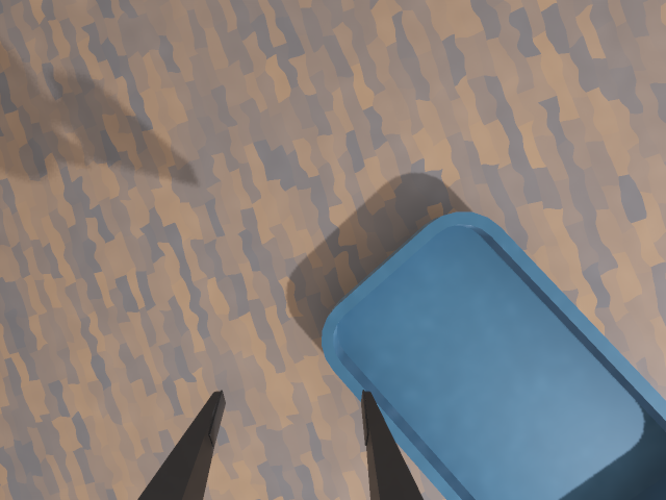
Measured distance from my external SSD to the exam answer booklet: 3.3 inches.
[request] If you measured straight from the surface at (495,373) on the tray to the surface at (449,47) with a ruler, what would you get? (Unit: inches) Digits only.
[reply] 7.7
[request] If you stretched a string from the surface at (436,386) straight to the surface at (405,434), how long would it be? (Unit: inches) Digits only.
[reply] 1.3
